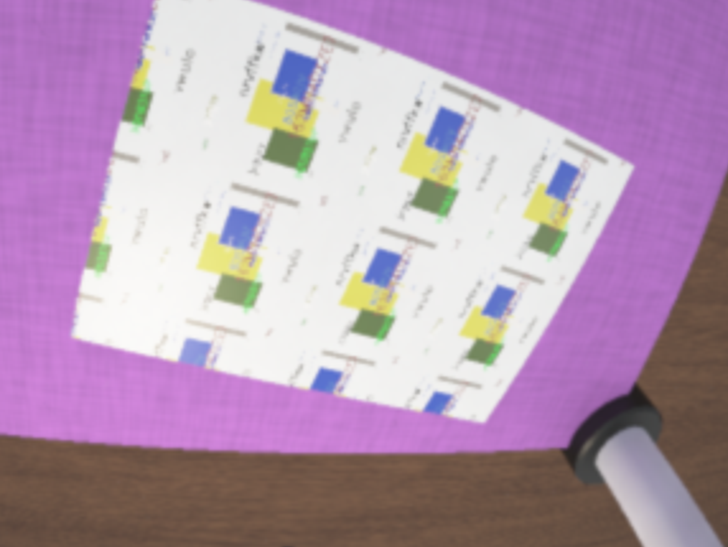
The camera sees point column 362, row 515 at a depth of 149.1 centimeters.
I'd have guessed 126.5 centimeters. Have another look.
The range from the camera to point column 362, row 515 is 149.1 centimeters.
